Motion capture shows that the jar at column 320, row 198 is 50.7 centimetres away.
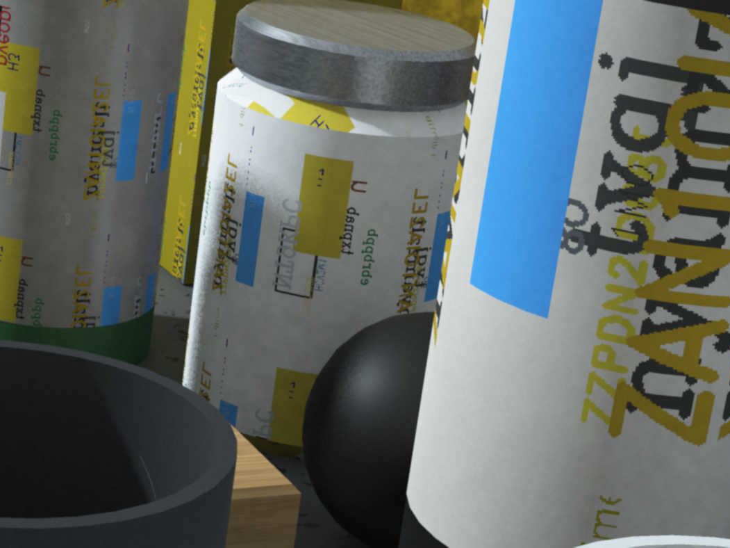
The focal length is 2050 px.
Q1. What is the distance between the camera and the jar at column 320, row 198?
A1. 50.7 centimetres

